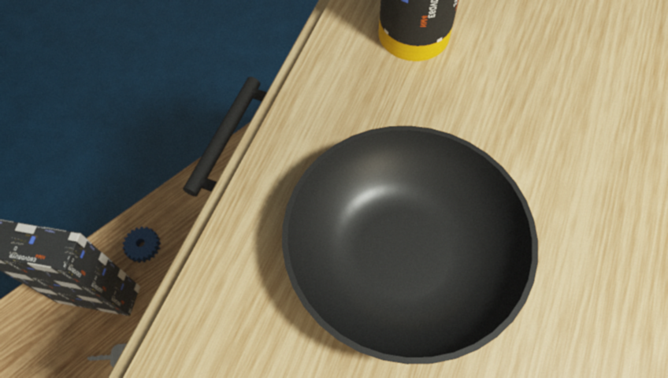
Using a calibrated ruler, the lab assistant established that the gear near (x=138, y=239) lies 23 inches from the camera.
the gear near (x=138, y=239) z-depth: 23 inches.
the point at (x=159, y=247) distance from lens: 23.1 inches.
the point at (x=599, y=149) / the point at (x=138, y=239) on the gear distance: 18.1 inches.
